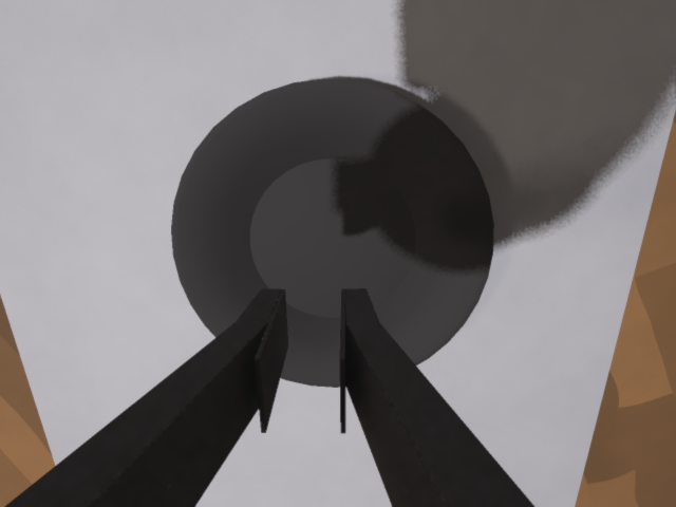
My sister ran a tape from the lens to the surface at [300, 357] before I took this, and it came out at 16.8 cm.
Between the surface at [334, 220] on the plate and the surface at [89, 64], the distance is 10.8 cm.
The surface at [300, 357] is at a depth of 16.8 cm.
